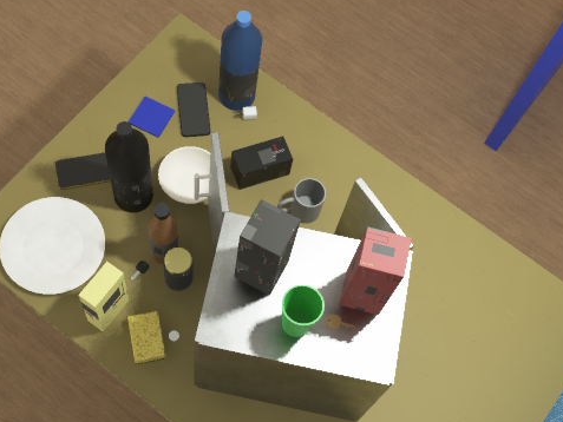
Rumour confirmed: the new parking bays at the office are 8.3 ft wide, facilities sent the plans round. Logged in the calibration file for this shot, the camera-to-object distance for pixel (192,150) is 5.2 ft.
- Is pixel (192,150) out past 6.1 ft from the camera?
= no
